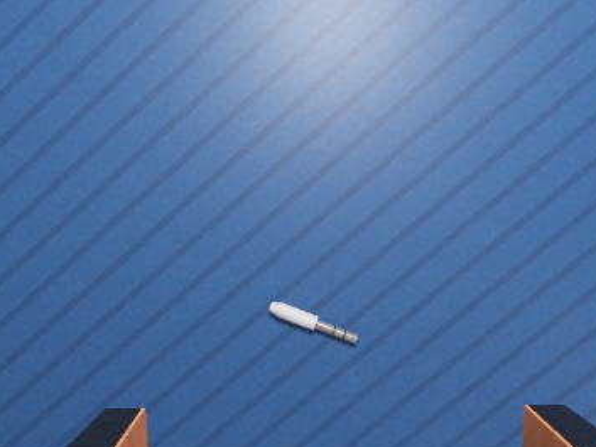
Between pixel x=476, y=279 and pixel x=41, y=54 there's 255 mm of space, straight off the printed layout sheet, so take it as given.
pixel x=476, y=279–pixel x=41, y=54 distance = 255 mm
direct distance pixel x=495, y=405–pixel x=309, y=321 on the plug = 111 mm
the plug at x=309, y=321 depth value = 270 mm
